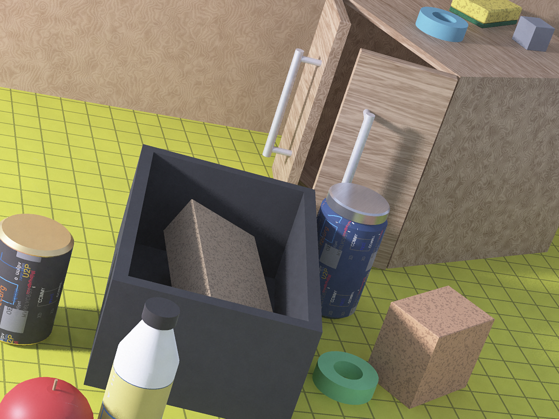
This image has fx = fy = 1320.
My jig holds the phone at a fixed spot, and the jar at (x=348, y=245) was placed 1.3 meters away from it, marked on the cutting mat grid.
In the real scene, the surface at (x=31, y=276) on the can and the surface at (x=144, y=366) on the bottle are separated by 0.171 meters, point to point.
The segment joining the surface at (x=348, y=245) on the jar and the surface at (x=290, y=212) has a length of 0.078 meters.
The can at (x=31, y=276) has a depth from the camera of 1.114 meters.
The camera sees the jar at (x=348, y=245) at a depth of 1.3 meters.
